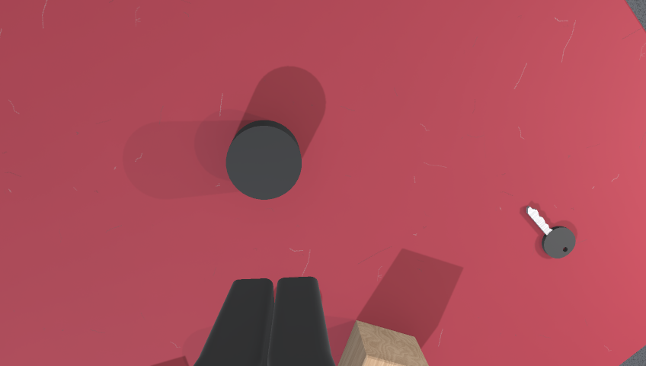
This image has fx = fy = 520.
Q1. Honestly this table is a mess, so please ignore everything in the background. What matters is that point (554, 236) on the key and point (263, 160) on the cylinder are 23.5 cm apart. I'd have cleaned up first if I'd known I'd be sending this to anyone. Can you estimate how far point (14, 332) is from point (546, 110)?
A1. 43 cm

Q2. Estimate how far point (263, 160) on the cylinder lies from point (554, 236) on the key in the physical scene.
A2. 23.5 cm

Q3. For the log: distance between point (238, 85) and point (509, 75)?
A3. 19.4 cm

